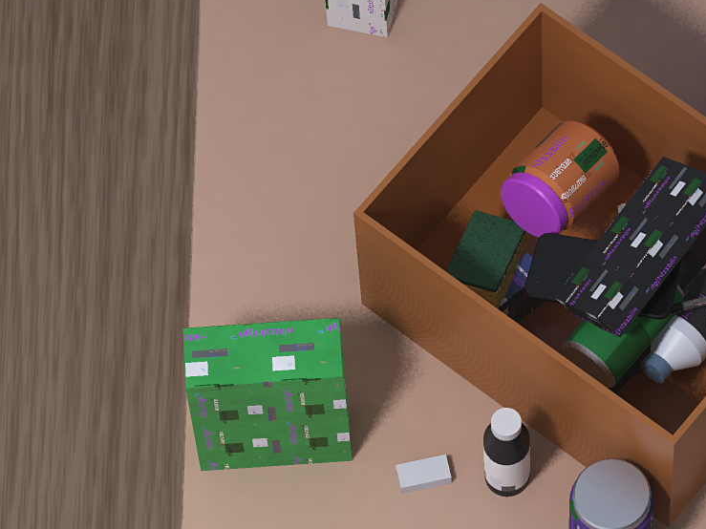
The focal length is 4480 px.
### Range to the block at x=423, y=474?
~4.53 m.

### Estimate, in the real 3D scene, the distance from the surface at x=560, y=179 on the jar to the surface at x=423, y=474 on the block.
~0.33 m.

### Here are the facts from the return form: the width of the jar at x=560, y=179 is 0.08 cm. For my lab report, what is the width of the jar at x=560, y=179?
About 0.08 m, going by the photo. Is 0.08 cm a typo?

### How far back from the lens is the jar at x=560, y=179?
~4.5 m.

